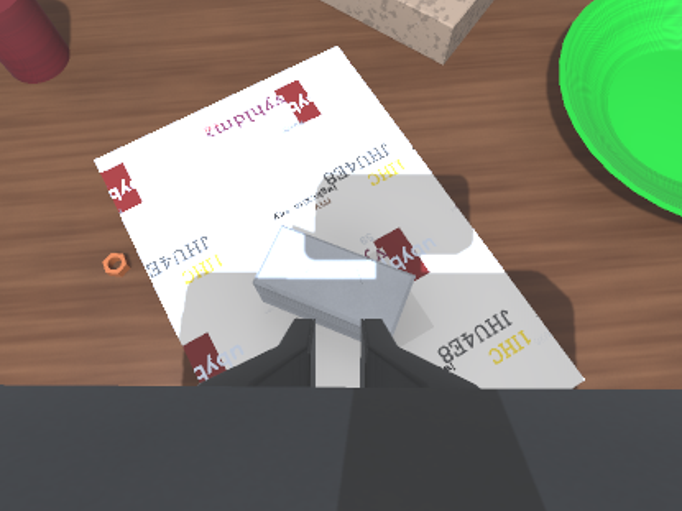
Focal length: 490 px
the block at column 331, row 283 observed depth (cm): 18.1
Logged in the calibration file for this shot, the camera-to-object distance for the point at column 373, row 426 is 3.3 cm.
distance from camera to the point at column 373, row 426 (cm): 3.3
